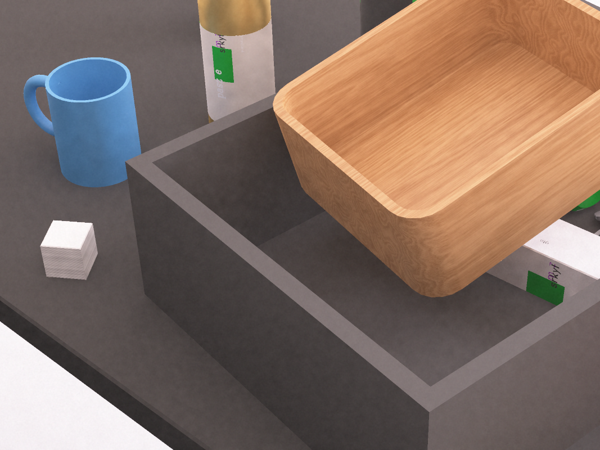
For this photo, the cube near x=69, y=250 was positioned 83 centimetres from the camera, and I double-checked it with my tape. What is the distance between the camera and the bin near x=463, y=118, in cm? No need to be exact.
about 82 centimetres

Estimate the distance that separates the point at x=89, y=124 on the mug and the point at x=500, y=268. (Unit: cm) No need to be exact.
about 31 centimetres

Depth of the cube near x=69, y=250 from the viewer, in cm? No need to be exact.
83 centimetres

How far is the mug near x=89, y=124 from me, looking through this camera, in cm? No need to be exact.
about 89 centimetres

